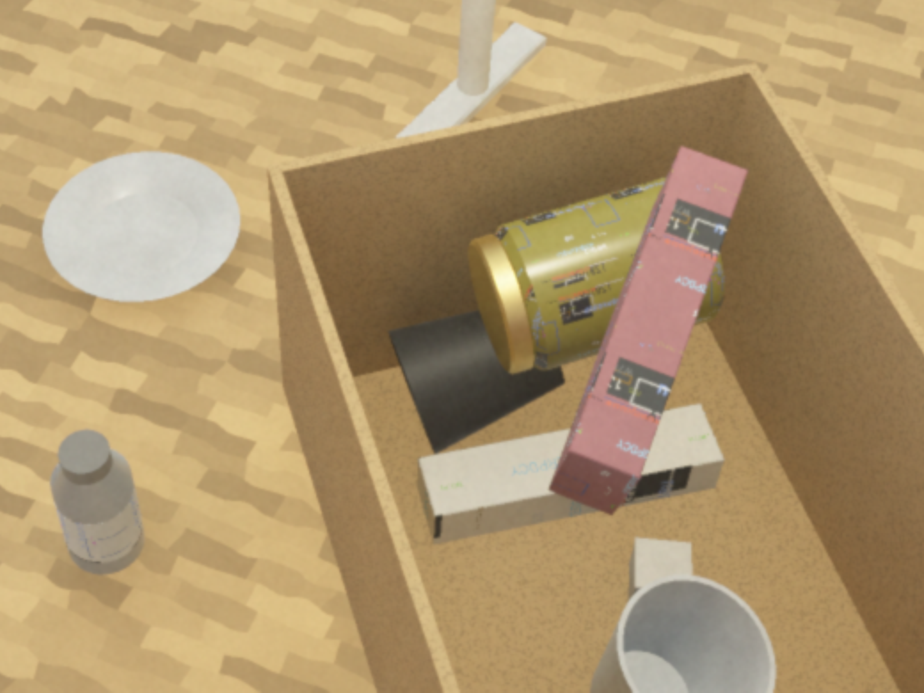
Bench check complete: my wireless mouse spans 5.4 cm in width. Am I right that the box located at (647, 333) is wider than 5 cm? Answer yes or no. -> no
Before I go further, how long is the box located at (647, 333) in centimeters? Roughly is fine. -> 19 cm
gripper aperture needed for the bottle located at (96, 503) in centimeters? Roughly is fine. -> 5 cm
